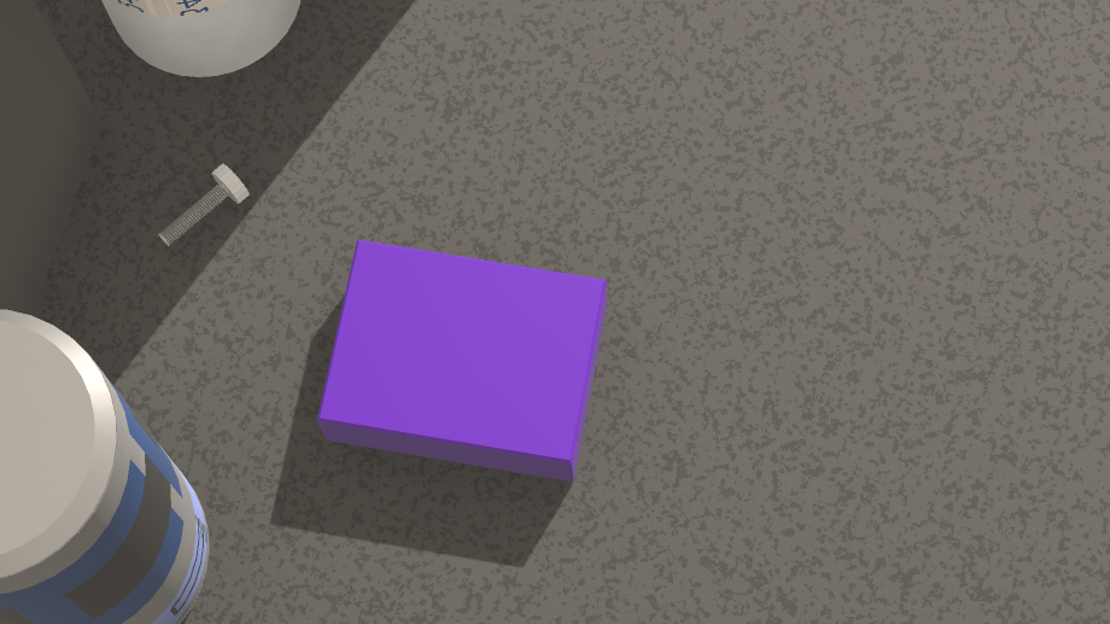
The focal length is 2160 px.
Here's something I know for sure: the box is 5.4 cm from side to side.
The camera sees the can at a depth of 36.4 cm.
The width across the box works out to 5.4 cm.
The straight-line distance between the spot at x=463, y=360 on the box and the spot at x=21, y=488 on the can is 11.1 cm.
